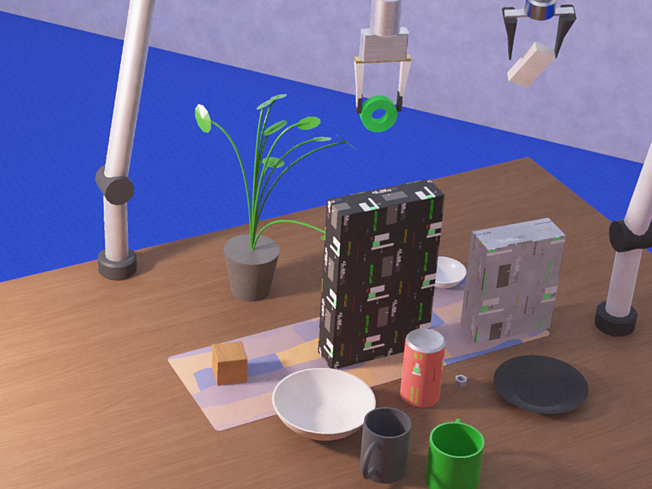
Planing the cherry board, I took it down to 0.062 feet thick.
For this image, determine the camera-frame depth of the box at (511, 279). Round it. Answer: 8 feet
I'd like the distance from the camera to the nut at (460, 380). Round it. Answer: 8 feet
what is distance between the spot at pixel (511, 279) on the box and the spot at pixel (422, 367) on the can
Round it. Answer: 1 foot
